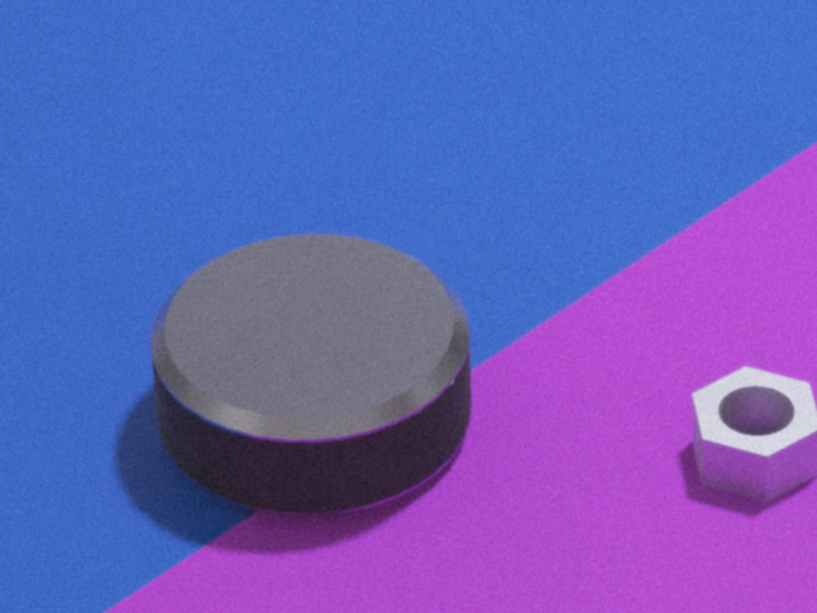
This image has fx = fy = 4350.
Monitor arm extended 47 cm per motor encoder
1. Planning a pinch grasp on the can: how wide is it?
8.4 cm
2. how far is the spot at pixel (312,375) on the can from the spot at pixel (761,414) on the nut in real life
12.4 cm
